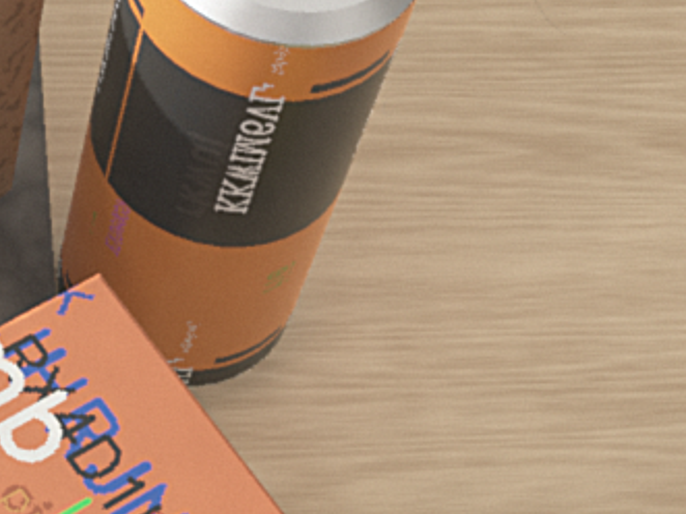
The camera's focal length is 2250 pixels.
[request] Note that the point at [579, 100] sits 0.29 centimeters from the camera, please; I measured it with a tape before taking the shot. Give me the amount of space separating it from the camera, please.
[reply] Roughly 56 centimeters. The 0.29 centimeters figure must have the wrong number or unit.
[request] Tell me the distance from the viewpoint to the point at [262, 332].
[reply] 47.9 centimeters
